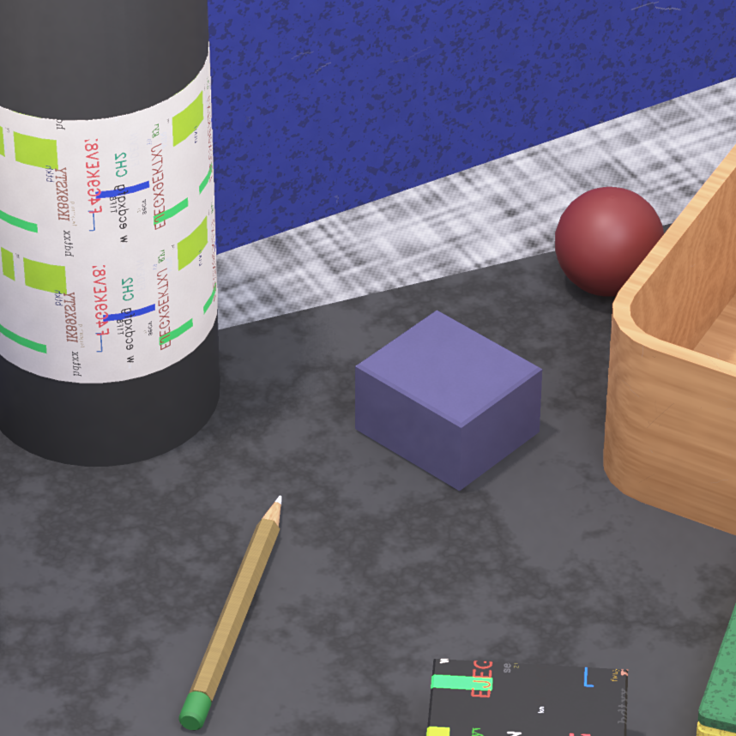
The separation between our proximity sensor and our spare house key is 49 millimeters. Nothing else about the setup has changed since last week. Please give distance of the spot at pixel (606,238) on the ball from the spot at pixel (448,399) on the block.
around 112 millimeters
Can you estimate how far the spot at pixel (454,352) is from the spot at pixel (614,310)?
around 72 millimeters
